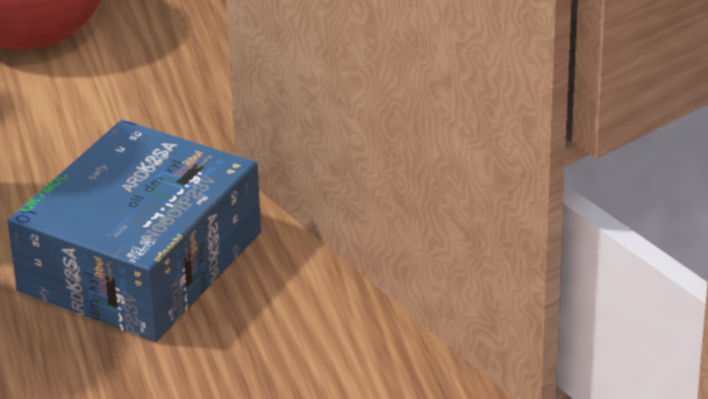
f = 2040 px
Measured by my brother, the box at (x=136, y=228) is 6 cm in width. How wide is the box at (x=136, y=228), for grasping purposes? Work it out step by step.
Actual size = 6.0 cm, as given
Answer: 6.0 cm
